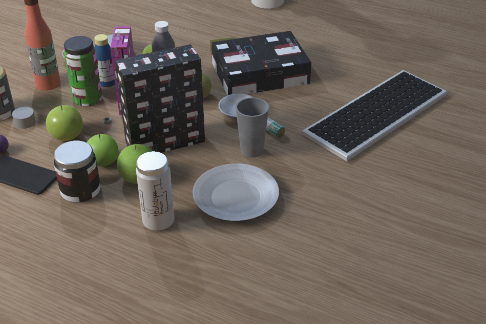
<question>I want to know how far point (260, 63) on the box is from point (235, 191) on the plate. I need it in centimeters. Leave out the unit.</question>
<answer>40</answer>
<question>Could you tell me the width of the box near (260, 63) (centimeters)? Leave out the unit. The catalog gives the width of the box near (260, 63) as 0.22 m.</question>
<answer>22</answer>
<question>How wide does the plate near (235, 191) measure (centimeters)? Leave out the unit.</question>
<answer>17</answer>
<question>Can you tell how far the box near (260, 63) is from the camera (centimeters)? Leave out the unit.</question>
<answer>177</answer>
